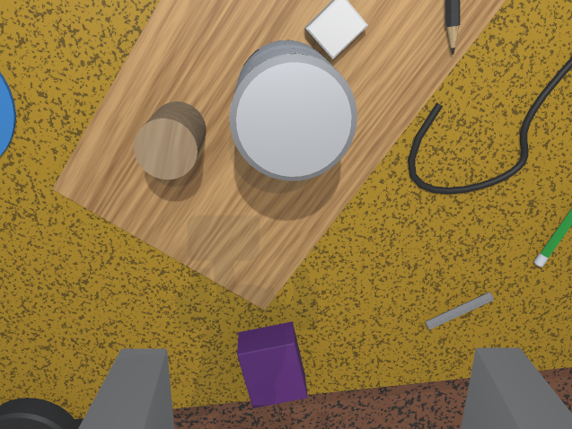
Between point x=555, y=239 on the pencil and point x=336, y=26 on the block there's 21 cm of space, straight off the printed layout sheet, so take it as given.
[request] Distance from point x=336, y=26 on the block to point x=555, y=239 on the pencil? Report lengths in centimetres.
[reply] 21 cm
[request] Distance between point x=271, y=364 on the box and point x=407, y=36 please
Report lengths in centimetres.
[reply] 23.1 cm
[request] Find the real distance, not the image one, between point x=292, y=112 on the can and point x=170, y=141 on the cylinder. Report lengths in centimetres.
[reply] 7.7 cm
